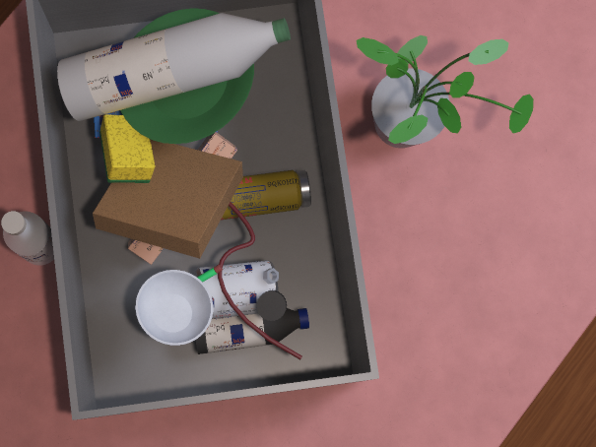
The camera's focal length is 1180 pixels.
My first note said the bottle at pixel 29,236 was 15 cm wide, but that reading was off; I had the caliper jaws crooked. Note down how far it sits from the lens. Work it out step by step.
True size ≈ 6.5 cm
Edge pixels: (5, 240), (51, 235)
Size in pixels = √((51 - 5)² + (240 - 235)²) = 46 px
Distance from the camera = focal length · true size / size in pixels = 1180 · 6.5 / 46 = 166.7 cm
